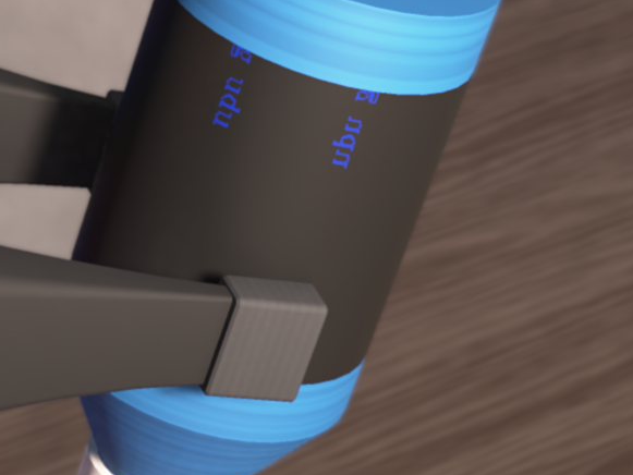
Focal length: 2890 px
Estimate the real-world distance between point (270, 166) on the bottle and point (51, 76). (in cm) 119.4
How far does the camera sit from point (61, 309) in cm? 47
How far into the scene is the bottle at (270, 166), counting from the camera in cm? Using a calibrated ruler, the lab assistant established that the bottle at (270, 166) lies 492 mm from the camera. 49.2
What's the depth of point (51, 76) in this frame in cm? 167.4
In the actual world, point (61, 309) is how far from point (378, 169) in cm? 6.3
